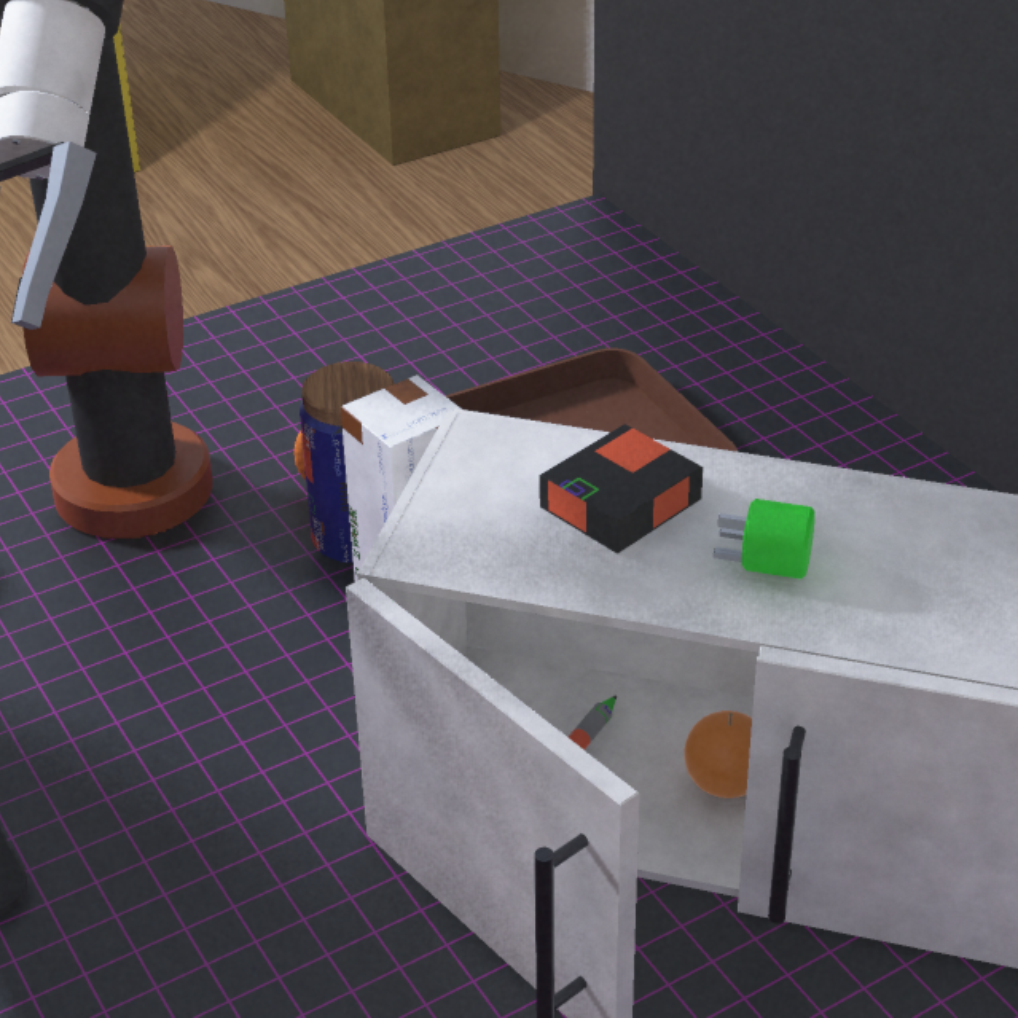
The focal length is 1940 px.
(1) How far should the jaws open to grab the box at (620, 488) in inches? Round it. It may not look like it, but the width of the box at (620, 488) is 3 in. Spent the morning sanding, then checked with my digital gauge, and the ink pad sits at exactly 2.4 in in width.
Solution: It's 3 in, as stated.
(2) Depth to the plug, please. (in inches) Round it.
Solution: The depth is 41 in.
